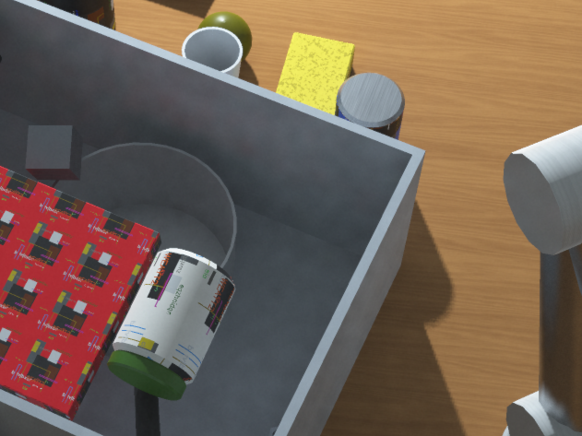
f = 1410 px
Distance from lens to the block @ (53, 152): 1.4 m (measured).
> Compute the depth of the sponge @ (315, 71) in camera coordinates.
The camera is 1.63 m from the sponge @ (315, 71).
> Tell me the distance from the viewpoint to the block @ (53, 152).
1.4 m.
